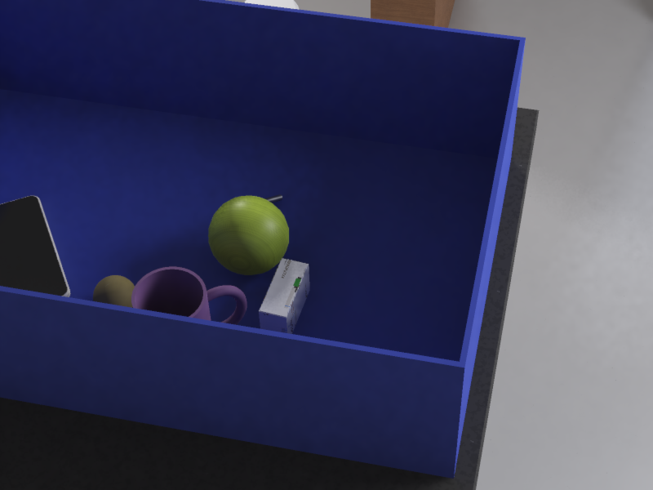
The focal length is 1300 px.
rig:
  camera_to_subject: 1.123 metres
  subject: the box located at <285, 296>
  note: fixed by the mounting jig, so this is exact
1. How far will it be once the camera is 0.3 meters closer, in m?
That comes to 0.823 meters.
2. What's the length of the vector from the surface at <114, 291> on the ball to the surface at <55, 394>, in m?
It comes to 0.105 meters.
